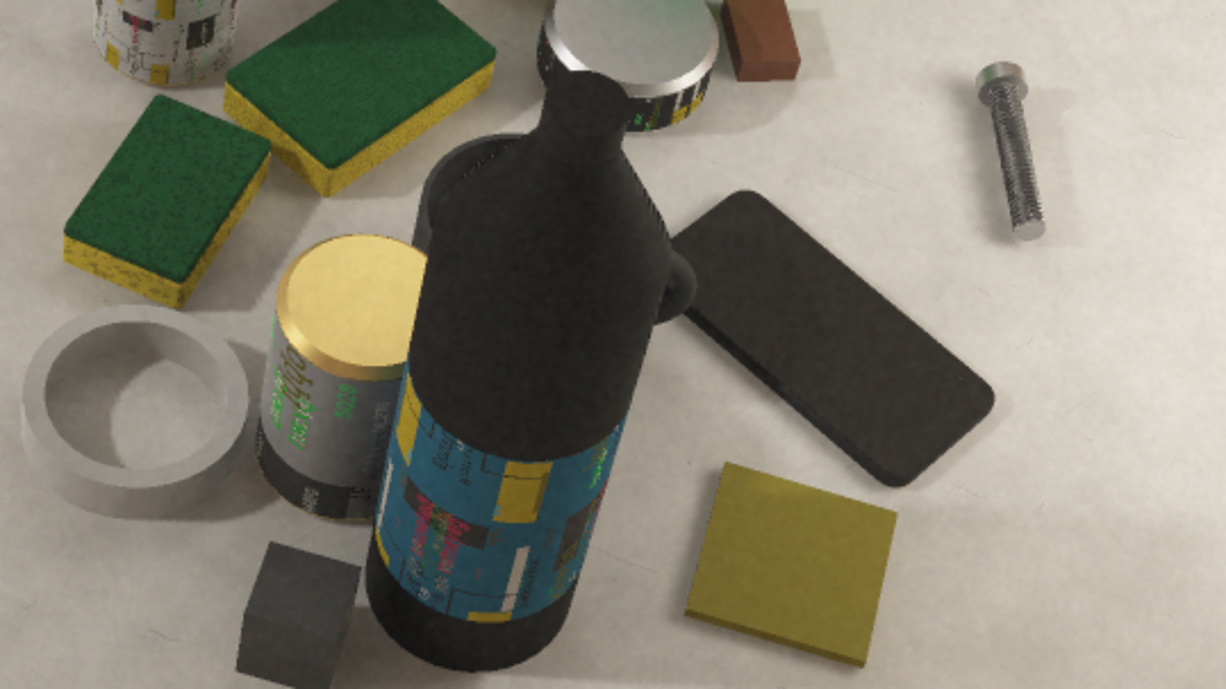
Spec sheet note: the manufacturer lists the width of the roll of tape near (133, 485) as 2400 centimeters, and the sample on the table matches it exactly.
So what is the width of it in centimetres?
That 2400 centimeters doesn't fit this picture. I'd estimate 9.2 centimeters.

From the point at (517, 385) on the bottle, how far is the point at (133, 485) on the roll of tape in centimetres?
23.1 centimeters.

